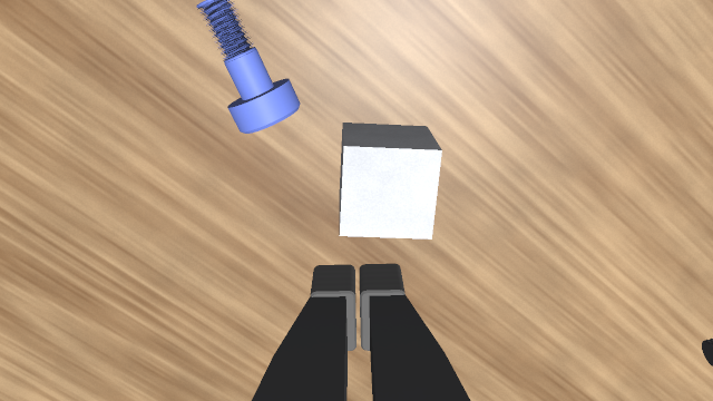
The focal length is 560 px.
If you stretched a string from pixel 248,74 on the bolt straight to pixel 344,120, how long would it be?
approximately 5.4 cm

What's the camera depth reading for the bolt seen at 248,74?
approximately 23.9 cm

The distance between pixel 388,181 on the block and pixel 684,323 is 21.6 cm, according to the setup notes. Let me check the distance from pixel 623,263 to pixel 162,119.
approximately 26.1 cm

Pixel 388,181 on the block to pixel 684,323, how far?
21.6 cm

